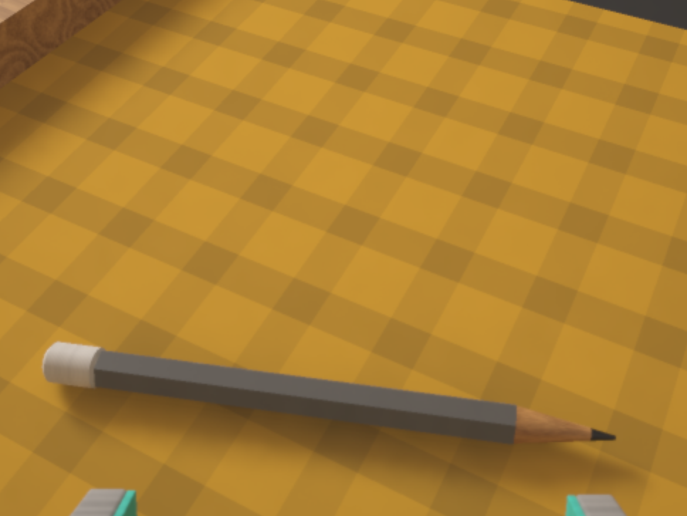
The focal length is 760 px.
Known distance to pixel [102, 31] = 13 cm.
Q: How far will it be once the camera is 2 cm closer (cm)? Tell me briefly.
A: Going by the figure you gave, it's 11 cm.
